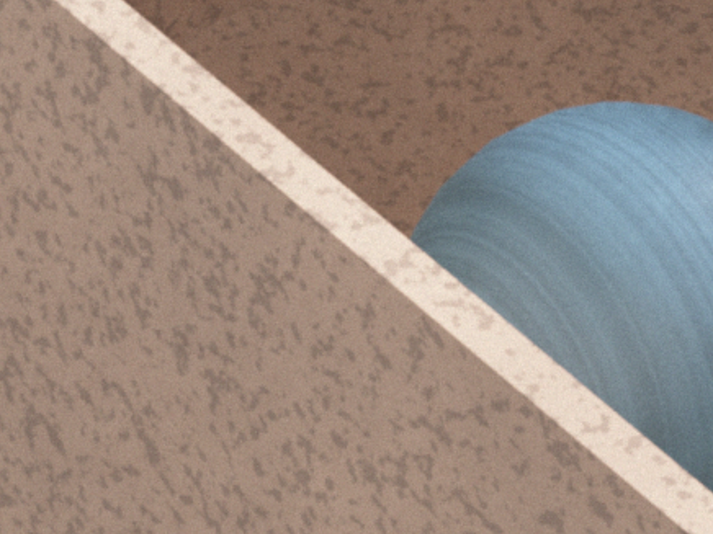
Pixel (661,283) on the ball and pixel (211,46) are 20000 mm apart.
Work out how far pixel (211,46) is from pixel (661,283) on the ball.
It looks closer to 149 mm, so I'd double-check that 20000 mm.
